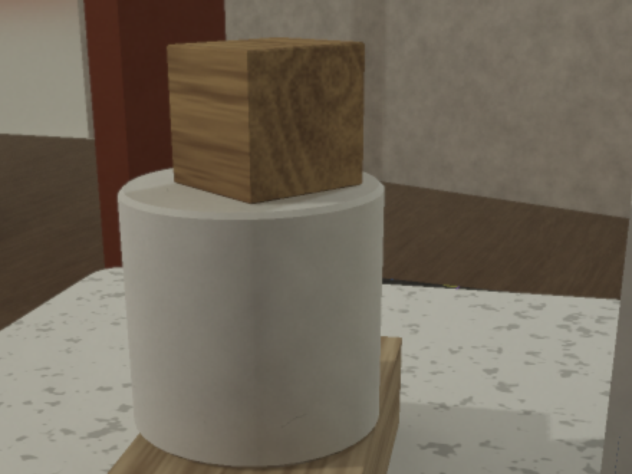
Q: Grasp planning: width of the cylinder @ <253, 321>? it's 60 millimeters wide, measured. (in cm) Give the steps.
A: Real size = 6.0 cm (from the question)
No estimate is needed, so the answer is 6.0 cm.
